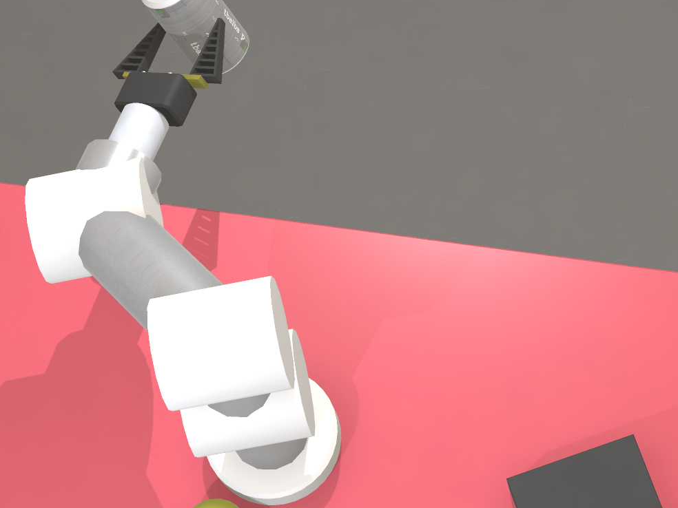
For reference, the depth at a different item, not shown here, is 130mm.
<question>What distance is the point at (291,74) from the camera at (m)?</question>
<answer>3.27 metres</answer>
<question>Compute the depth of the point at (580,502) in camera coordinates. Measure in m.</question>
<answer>2.17 metres</answer>
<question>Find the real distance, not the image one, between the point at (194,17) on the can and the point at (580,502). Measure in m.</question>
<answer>0.62 metres</answer>
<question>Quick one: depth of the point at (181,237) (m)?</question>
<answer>2.38 metres</answer>
